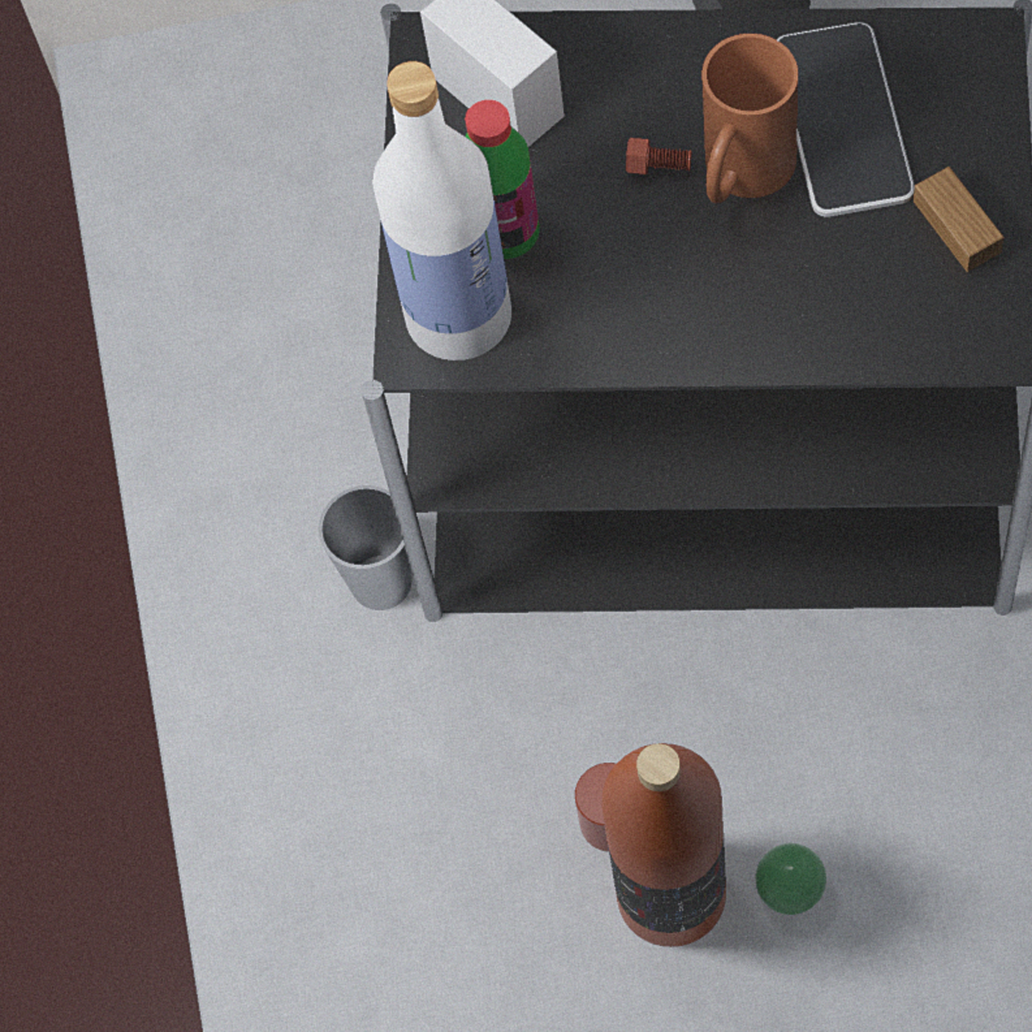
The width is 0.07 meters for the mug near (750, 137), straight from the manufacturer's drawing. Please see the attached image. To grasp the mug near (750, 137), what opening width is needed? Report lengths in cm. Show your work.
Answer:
True span = 7.0 cm, as given
Answer: 7.0 cm
